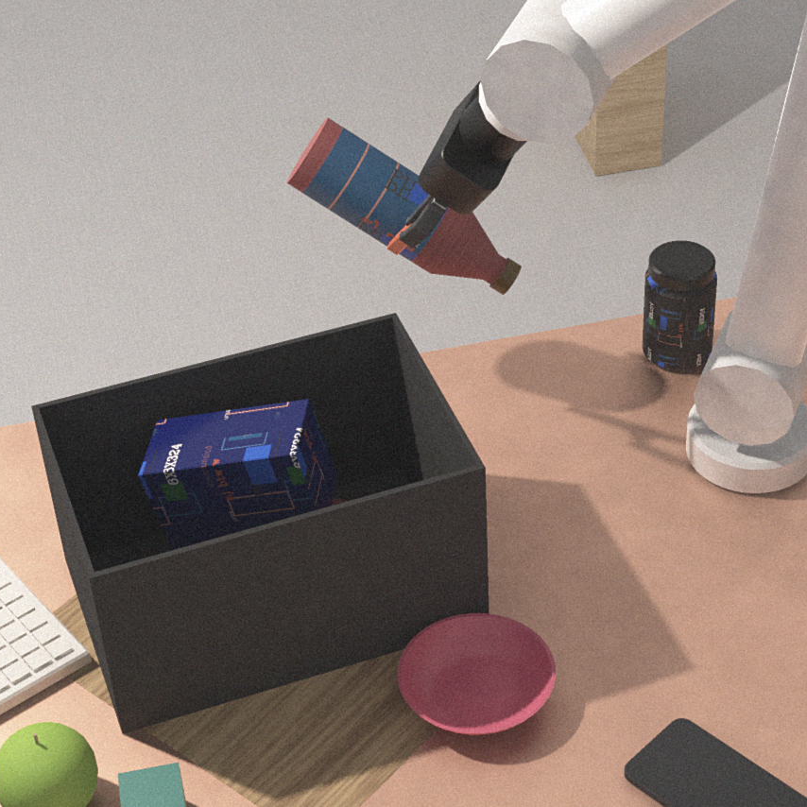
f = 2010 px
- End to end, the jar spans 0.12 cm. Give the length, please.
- I think there's been a mix-up: it looks like 0.12 m, not 0.12 cm.
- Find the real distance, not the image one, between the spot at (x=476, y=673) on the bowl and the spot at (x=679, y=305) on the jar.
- Looks like 0.41 m.
